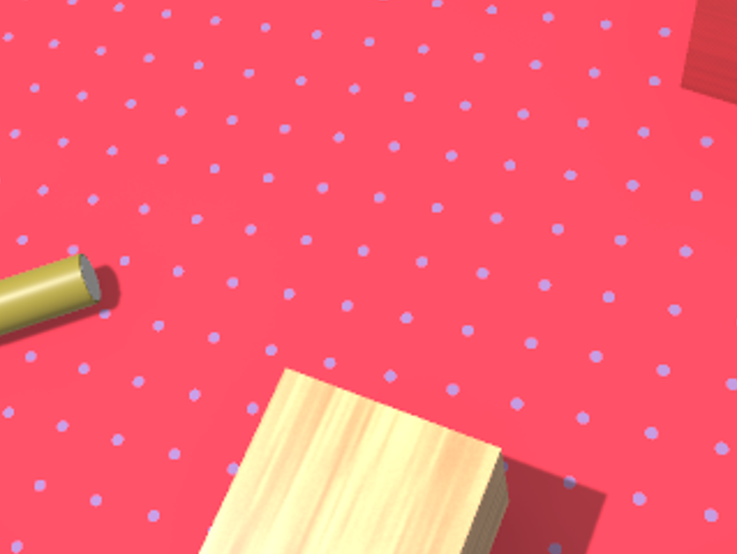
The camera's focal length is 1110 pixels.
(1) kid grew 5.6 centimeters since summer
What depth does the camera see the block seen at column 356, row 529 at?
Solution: about 22 centimeters
